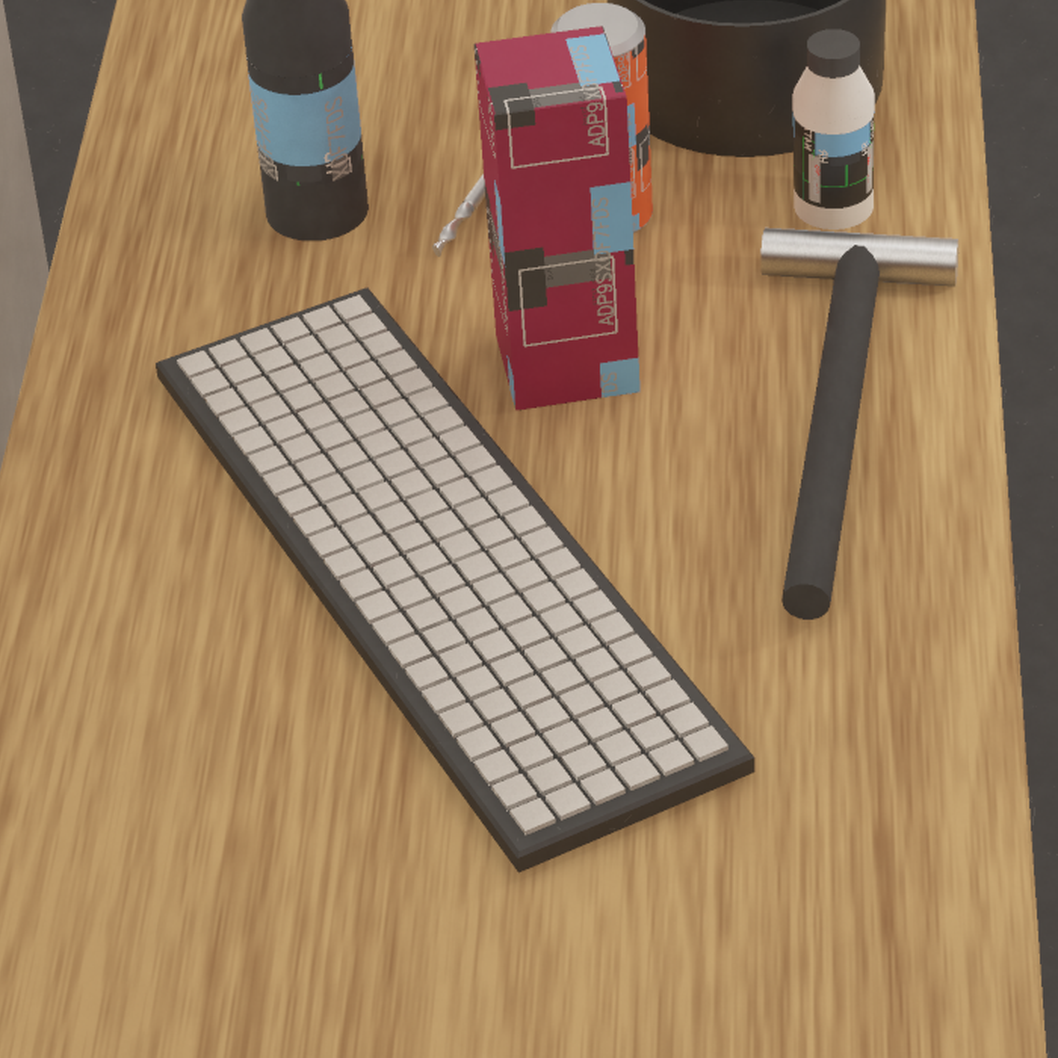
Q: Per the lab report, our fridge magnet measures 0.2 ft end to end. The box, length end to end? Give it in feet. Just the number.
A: 0.7
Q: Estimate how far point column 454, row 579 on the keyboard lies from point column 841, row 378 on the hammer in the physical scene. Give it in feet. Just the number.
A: 0.8
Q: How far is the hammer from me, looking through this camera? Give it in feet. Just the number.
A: 6.7
